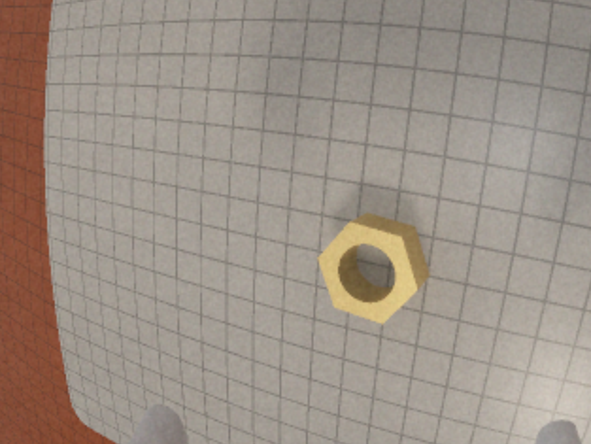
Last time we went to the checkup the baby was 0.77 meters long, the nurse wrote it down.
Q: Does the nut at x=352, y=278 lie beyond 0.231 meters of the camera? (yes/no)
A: No.
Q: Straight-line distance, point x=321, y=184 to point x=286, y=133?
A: About 0.024 meters.
